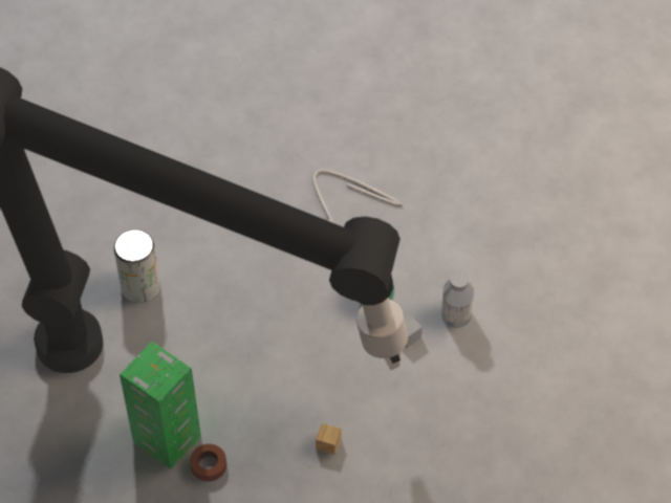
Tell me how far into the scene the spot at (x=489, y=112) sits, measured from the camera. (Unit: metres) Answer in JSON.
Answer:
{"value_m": 3.31}
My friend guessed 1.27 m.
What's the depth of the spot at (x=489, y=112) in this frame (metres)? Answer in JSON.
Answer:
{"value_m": 3.31}
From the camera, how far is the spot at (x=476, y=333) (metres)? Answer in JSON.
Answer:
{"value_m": 3.04}
